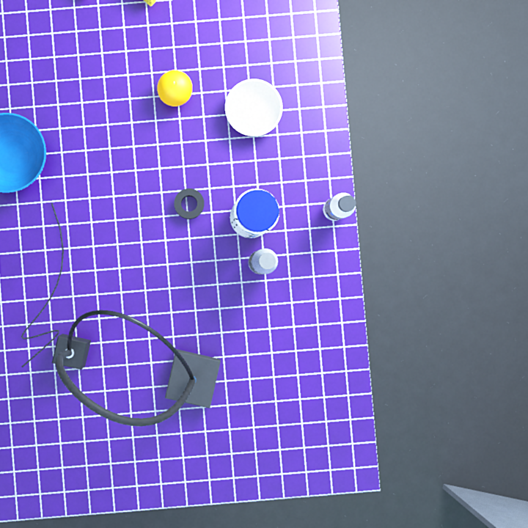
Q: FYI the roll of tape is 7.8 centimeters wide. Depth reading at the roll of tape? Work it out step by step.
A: True span = 7.8 cm (from the question)
Edges: (174, 203), (204, 203)
Span in pixels = 204 - 174 = 30 px
Focal length ≈ 660 px
Distance = focal length · true span / span in pixels = 660 · 7.8 / 30 = 171.6 cm
